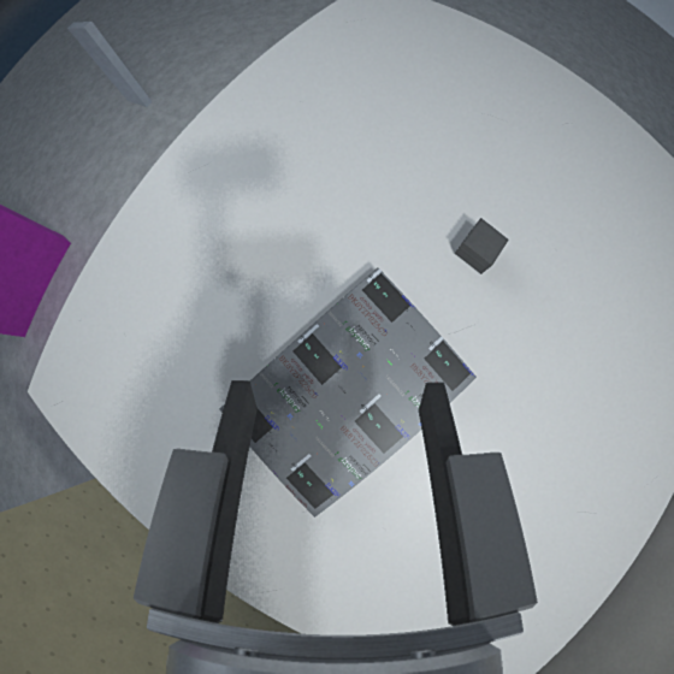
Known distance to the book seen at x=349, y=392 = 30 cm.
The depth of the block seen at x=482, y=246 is 30 cm.
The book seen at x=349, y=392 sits 30 cm from the camera.
